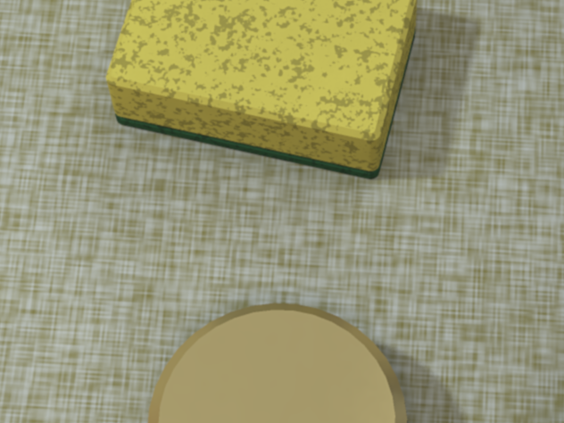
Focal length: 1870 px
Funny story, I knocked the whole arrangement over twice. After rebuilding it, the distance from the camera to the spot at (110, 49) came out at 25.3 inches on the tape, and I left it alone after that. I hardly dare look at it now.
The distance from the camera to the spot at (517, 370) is 23.2 inches.
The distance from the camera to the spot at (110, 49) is 25.3 inches.
